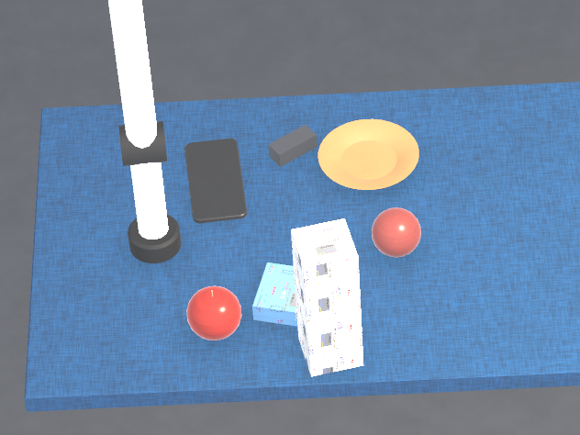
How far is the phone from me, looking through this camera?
4.05 meters.
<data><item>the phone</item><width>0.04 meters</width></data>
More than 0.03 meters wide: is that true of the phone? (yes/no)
Yes.
